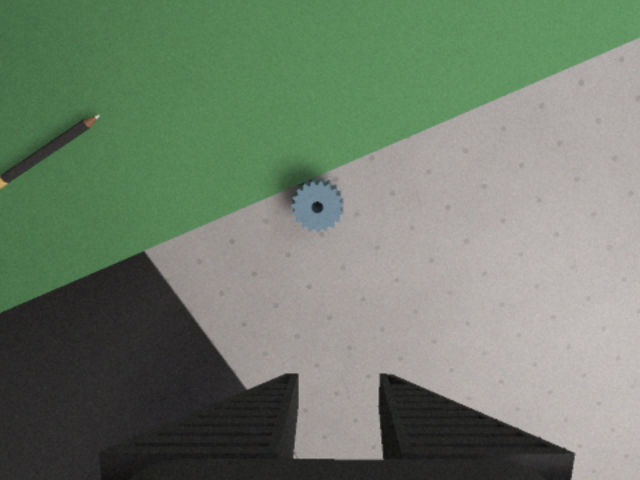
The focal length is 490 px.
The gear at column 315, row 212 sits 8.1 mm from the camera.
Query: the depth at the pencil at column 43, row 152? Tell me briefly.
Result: Roughly 384 mm.
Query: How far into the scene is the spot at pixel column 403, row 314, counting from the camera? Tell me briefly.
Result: Somewhere near 416 mm.
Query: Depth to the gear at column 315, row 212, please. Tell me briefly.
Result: That 8.1 mm doesn't fit this picture. I'd estimate 372 mm.
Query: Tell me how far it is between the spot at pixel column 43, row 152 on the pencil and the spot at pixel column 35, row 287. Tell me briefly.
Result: Close to 114 mm.
